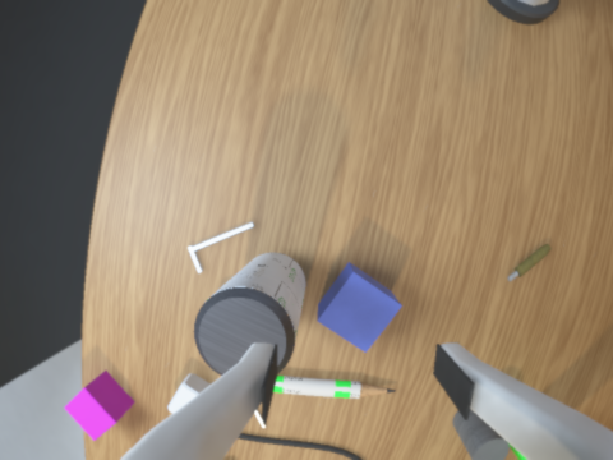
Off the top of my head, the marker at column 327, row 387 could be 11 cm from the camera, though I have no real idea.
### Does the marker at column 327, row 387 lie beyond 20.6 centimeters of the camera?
yes

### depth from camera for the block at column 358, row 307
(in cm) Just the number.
26.8

